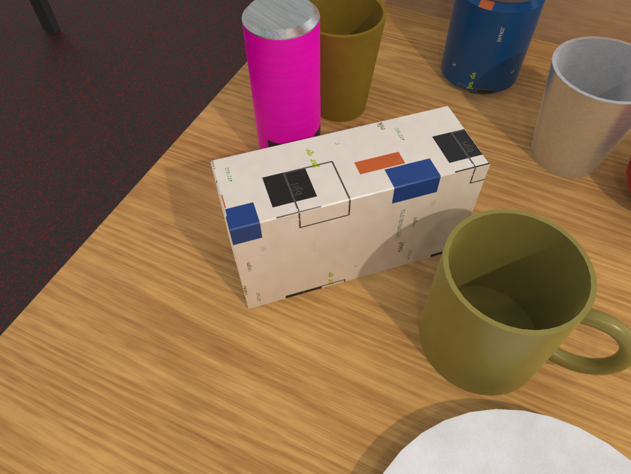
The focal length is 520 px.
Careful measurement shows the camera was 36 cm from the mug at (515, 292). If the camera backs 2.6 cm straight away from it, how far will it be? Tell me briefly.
That comes to 38.6 cm.
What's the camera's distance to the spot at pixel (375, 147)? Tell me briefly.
Depth: 33.2 cm.
